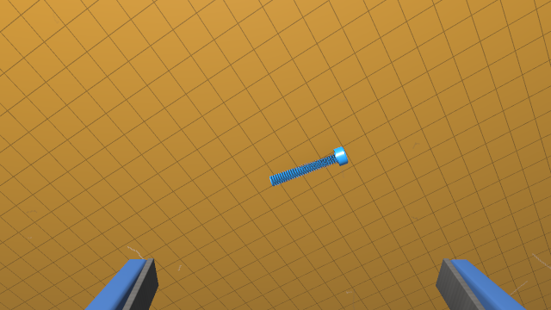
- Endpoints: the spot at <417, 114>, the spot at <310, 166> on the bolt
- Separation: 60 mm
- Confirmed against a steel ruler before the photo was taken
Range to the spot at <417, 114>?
161 mm
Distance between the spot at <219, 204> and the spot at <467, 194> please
139 mm
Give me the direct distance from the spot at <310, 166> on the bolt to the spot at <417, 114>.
60 mm
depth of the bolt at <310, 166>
164 mm
